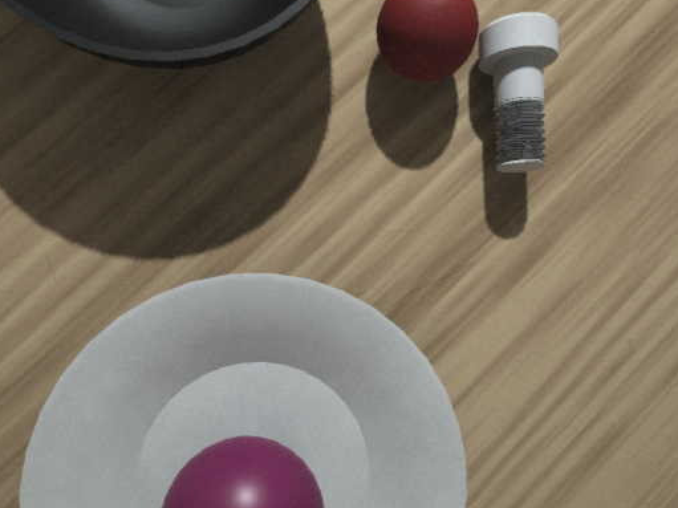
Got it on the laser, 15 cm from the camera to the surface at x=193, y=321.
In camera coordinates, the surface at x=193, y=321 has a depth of 15 cm.
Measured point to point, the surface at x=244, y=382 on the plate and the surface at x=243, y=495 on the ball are 4.3 cm apart.
